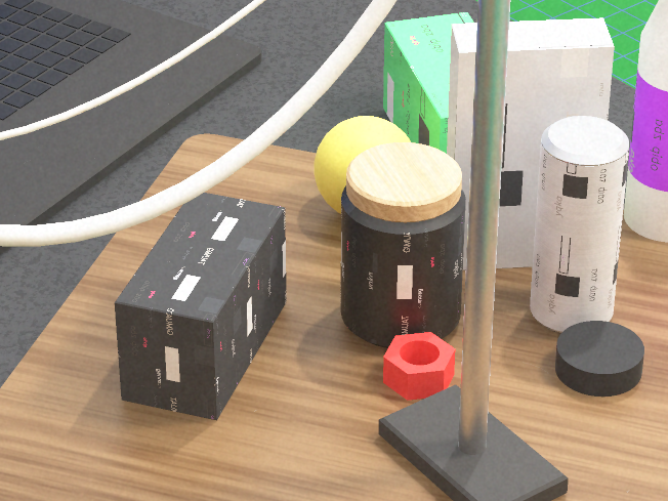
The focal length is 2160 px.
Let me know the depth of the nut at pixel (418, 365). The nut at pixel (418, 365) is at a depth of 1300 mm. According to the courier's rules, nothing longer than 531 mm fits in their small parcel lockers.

1300 mm

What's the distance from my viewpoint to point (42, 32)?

1651 mm

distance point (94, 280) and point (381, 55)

351 mm

